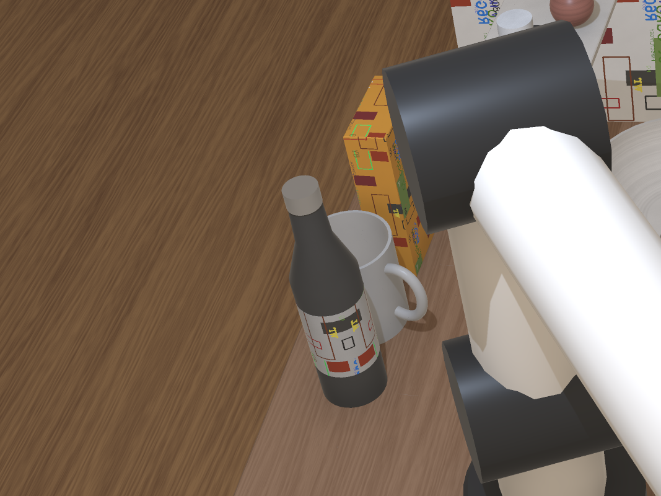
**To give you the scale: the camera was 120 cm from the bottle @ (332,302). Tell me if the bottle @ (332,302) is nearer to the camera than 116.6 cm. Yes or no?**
no

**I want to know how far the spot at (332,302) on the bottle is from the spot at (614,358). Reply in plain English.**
Straight line: 45 cm.

